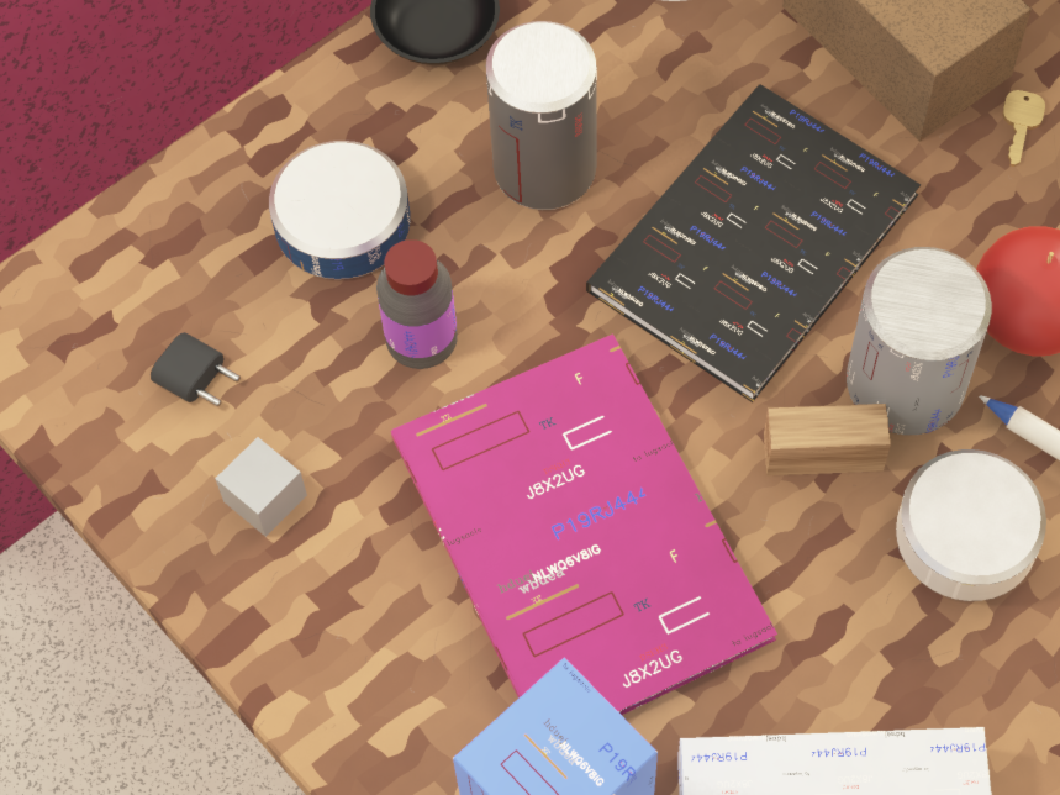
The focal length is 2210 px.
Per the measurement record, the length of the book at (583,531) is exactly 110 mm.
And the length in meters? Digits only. 0.11
